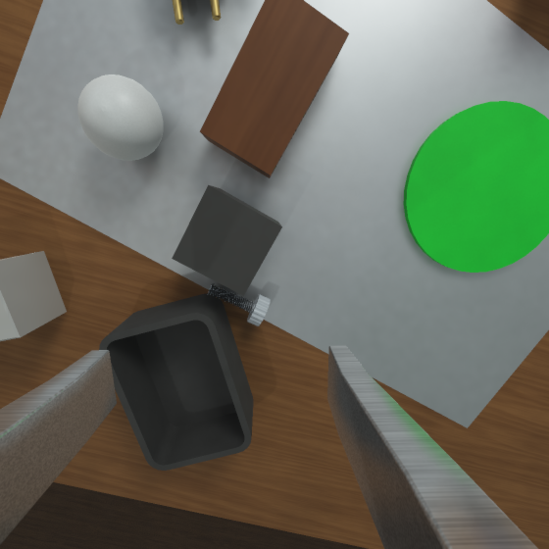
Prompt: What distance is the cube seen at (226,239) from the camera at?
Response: around 154 millimeters

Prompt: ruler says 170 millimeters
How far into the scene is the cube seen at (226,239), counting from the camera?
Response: 170 millimeters

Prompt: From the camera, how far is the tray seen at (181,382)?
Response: around 238 millimeters

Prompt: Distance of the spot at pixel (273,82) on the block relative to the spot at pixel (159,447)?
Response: around 251 millimeters

